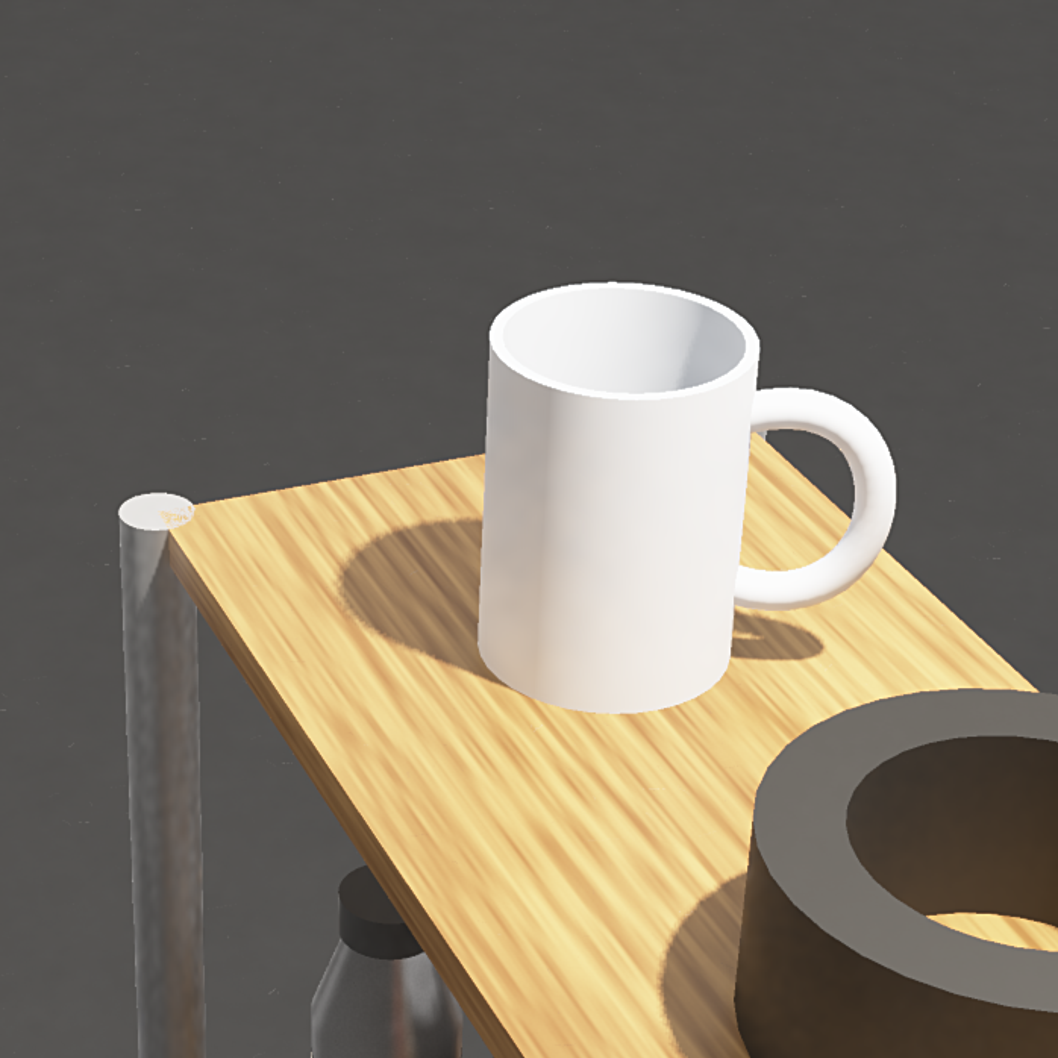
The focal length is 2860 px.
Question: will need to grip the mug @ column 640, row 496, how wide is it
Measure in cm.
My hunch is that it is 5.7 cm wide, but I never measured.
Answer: 10.1 cm

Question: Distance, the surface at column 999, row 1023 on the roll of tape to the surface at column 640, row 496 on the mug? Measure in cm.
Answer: 18.3 cm

